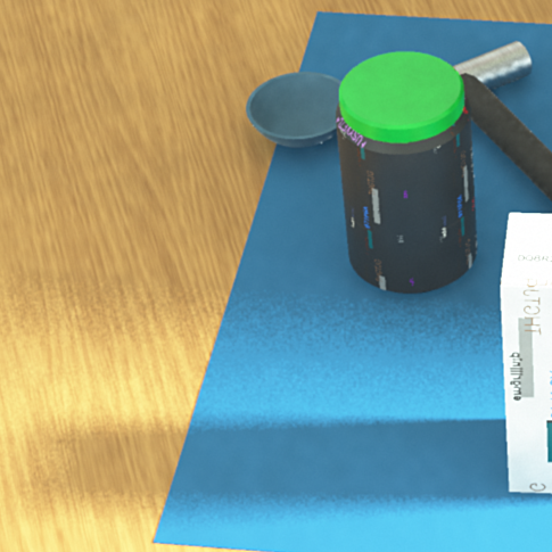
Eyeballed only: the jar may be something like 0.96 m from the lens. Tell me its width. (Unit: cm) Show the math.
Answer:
Distance ≈ 173.4 cm
Endpoints: (342, 175), (473, 169)
Apparent span = √((473 − 342)² + (175 − 169)²) = 131 px
Focal length ≈ 2620 px
Real span = distance × apparent span ÷ focal length = 173.4 × 131 ÷ 2620 = 8.7 cm
